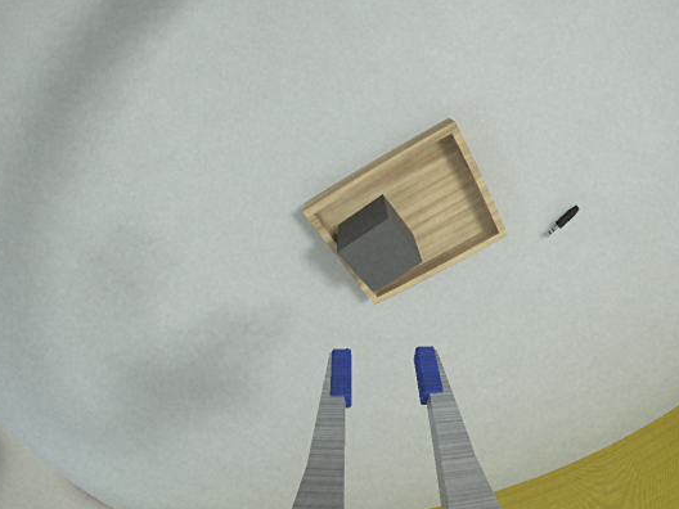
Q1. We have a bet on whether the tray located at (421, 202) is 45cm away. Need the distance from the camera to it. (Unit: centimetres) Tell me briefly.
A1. Maybe 24.5cm.

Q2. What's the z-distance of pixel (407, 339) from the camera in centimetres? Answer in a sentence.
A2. It's about 31.8cm away.

